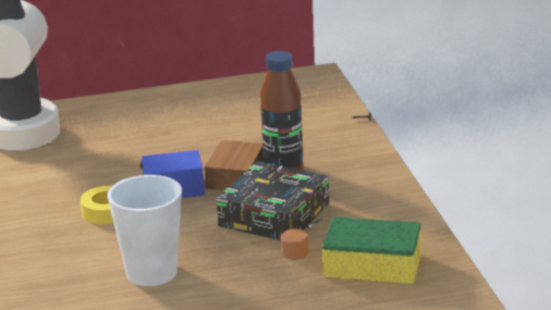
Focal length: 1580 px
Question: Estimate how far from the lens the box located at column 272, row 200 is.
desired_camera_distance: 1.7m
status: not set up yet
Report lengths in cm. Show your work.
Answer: True size: about 11.0 cm
Opposite edges: (225, 191), (321, 211)
Size in pixels = sqrt((321 - 225)^2 + (211 - 191)^2) = 98 px
Depth = focal length * true size / size in pixels = 1580 * 11.0 / 98 = 177.3 cm
